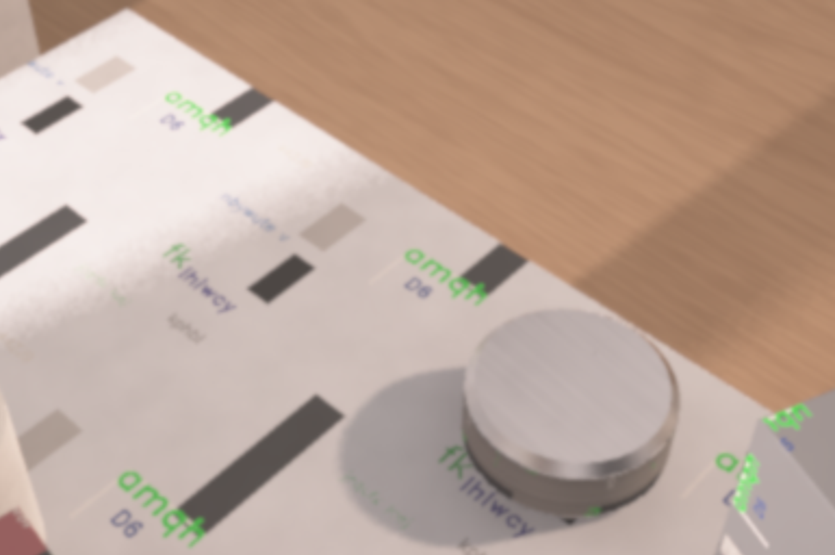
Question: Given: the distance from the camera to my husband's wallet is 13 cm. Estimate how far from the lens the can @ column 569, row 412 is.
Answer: 52.4 cm.

